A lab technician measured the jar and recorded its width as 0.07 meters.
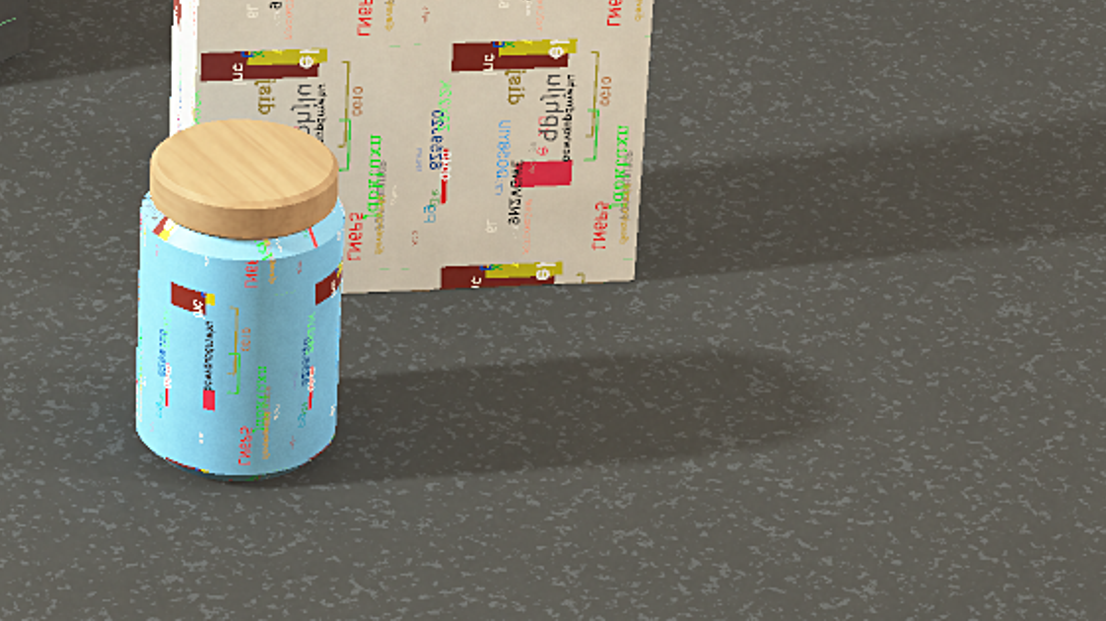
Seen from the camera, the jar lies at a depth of 1.84 meters.
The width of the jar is 0.07 meters.
